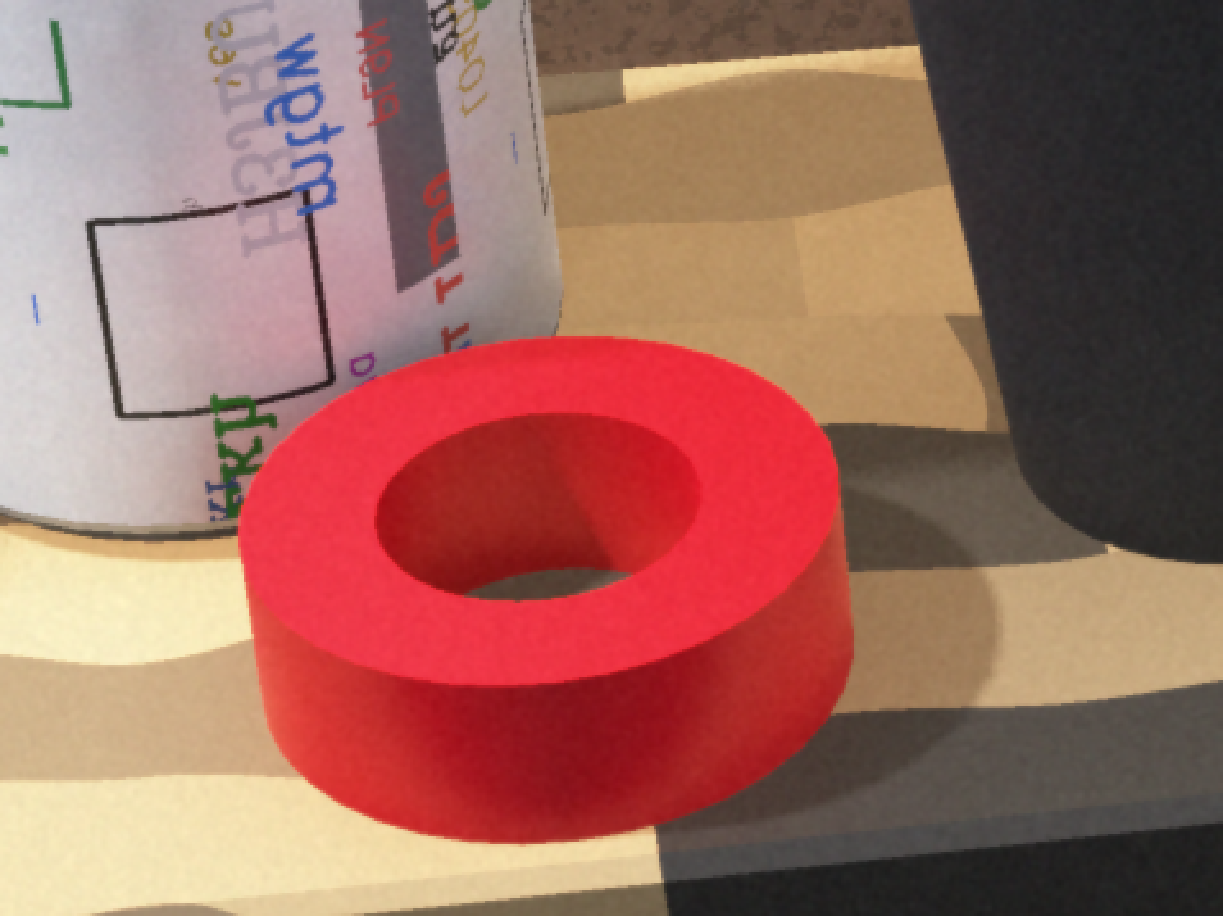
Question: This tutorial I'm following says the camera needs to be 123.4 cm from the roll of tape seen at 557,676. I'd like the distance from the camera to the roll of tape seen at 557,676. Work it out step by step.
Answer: Actual size ≈ 5.7 cm
Edges: (249, 620), (843, 560)
Apparent size = √((843 - 249)² + (620 - 560)²) = 597 px
Focal length ≈ 8680 px
Depth = focal length · actual size / apparent size = 8680 · 5.7 / 597 = 82.9 cm
